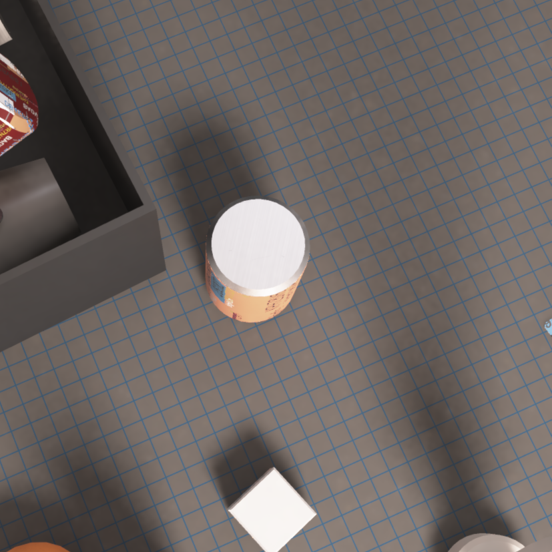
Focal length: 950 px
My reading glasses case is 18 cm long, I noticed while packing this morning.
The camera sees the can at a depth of 66.5 cm.
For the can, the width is 7.2 cm.
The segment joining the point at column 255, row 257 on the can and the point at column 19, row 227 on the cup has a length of 17.7 cm.
